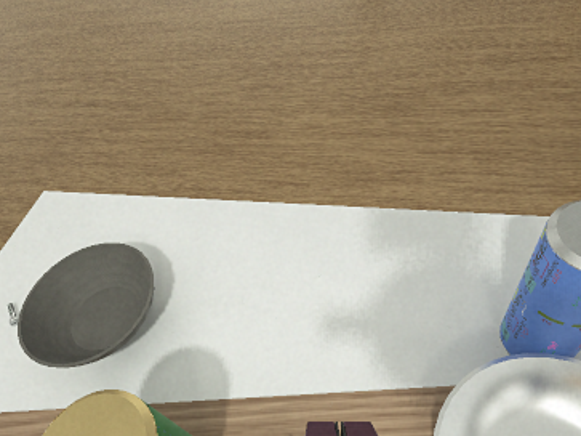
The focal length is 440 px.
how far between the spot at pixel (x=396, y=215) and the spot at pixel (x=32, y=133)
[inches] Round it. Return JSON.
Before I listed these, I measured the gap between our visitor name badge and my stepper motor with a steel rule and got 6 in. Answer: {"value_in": 102}
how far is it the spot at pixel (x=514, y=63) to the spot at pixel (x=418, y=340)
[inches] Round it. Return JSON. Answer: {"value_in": 84}
